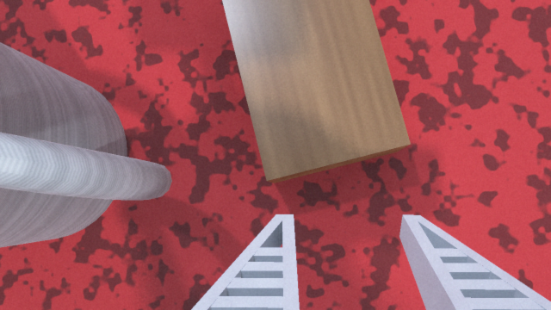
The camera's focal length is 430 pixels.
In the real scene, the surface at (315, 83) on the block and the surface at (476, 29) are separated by 6.9 cm, point to point.
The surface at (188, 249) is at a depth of 16.4 cm.
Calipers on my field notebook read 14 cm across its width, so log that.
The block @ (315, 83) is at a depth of 14.1 cm.
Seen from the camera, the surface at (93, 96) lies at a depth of 16 cm.
